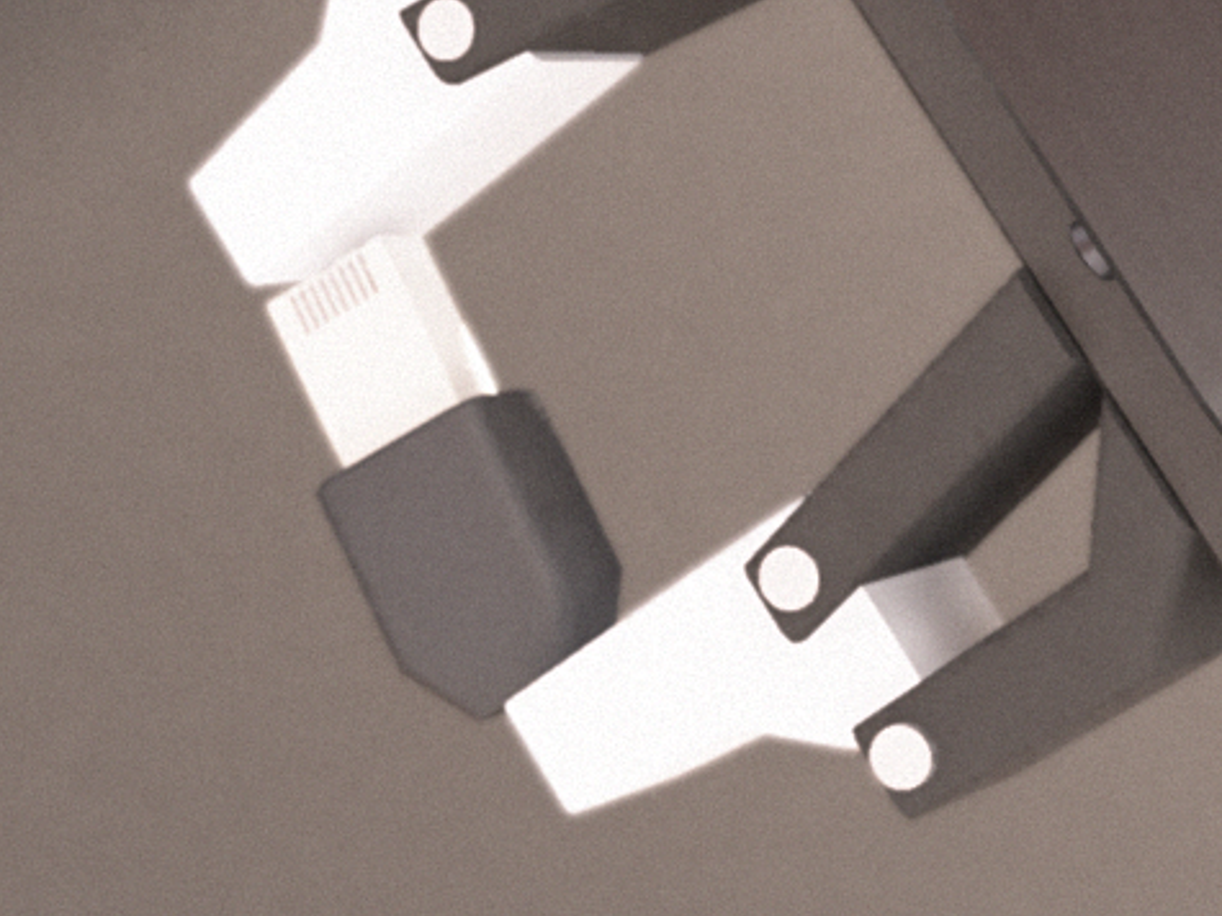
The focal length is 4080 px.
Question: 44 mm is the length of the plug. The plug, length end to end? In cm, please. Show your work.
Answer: True span ~ 4.4 cm (your figure)
No estimate is needed, so the answer is 4.4 cm.
